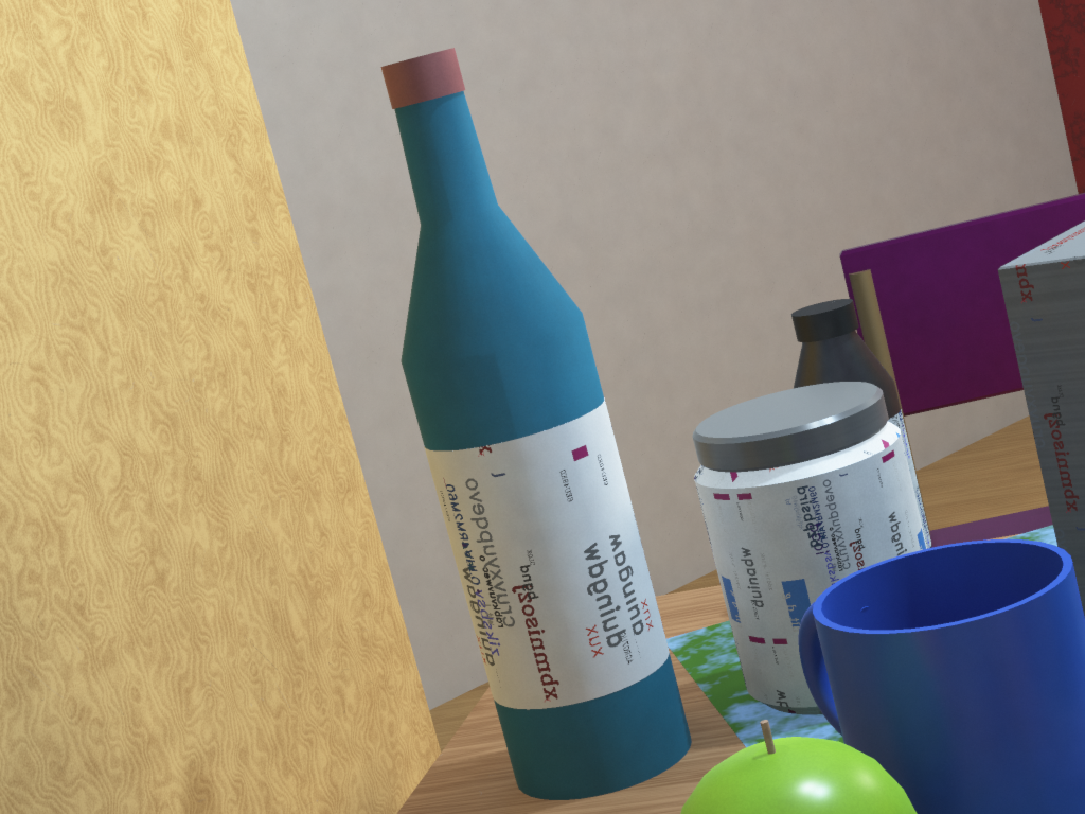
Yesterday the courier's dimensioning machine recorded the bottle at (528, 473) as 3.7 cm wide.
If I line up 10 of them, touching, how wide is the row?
37 cm
